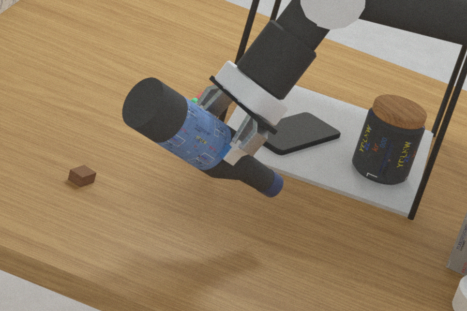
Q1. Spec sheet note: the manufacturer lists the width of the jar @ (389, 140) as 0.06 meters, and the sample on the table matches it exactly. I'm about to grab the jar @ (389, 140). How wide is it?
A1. 0.06 meters

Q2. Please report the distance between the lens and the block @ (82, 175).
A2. 1.46 meters

